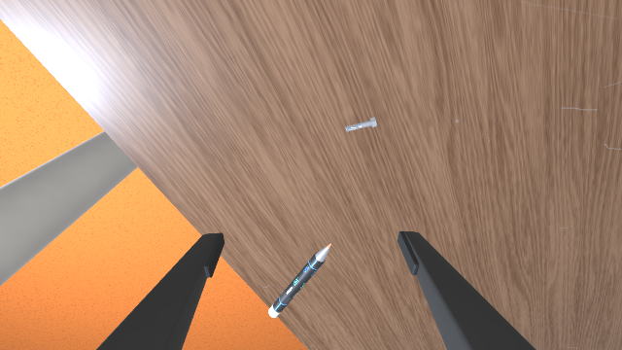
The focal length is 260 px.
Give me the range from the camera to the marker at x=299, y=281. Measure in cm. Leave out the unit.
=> 25
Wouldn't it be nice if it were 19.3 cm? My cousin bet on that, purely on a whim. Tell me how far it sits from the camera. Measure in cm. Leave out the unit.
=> 25
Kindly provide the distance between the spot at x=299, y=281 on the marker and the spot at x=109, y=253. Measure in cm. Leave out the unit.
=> 173.4
